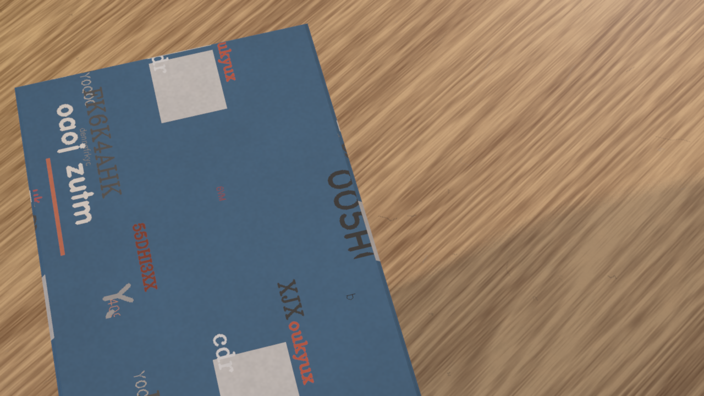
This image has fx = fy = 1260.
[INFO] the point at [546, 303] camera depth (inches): 16
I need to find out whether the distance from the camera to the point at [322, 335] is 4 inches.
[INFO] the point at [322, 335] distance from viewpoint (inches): 9
